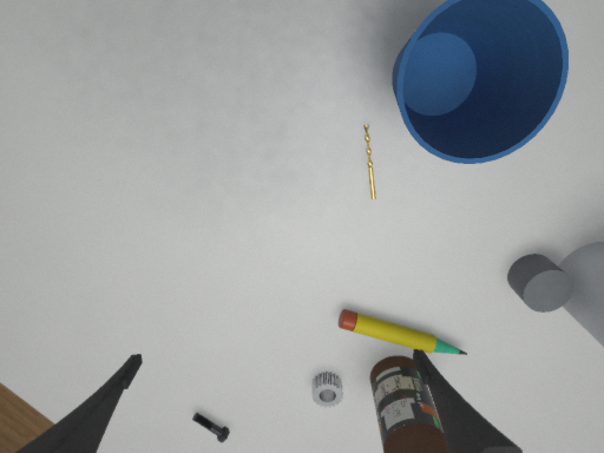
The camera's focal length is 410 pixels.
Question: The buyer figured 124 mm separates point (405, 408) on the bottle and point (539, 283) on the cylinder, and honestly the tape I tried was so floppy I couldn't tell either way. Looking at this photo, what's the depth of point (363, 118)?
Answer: 299 mm.

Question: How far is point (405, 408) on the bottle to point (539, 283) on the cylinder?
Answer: 141 mm.

